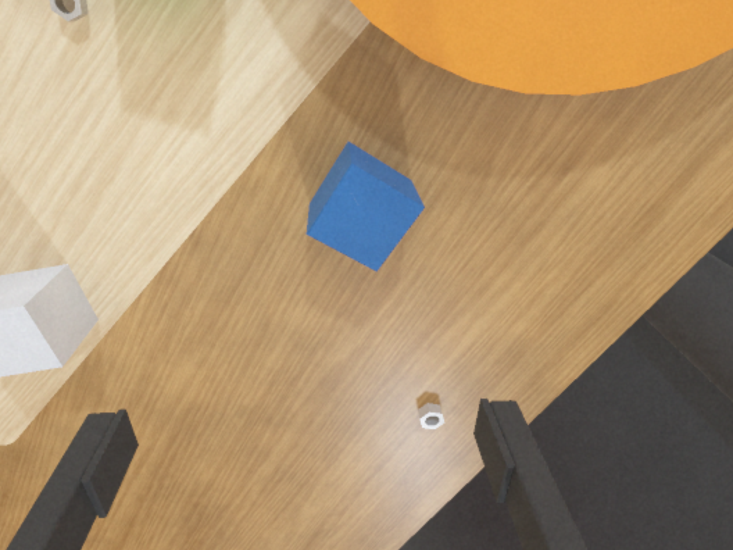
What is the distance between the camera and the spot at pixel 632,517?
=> 0.444 m
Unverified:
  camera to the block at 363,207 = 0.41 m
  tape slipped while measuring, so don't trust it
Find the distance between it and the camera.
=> 0.155 m
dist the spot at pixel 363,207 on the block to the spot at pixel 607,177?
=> 0.111 m
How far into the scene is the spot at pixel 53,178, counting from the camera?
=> 0.171 m
